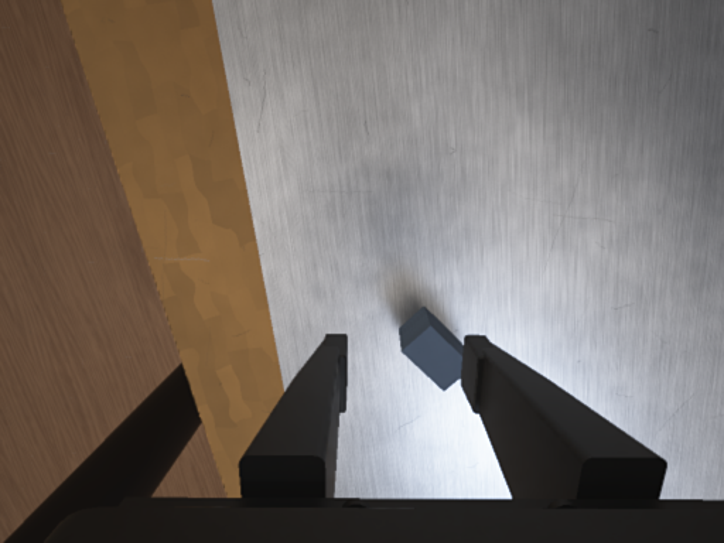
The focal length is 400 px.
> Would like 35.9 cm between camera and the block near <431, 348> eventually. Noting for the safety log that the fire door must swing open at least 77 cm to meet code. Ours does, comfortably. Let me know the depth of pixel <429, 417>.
Roughly 24.9 cm
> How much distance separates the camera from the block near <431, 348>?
Roughly 20.4 cm
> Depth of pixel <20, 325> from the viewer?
Roughly 106.2 cm
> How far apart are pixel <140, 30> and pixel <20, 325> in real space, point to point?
Roughly 120.9 cm
